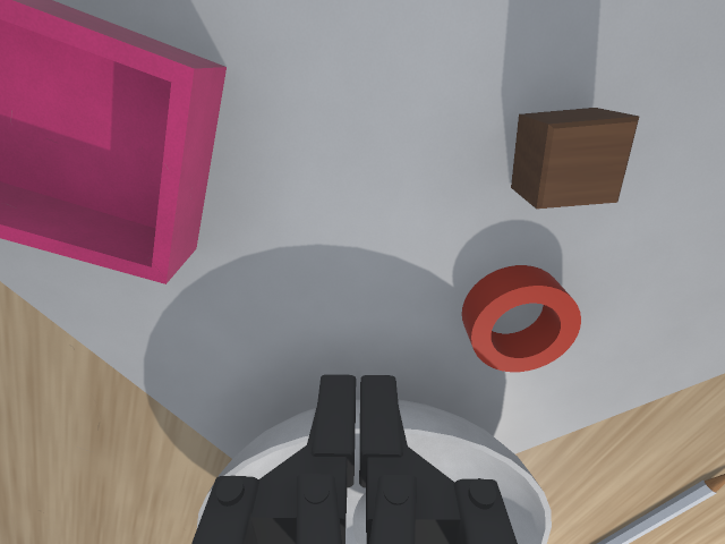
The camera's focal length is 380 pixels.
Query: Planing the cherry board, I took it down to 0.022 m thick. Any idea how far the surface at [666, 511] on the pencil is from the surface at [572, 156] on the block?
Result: Approximately 0.296 m.
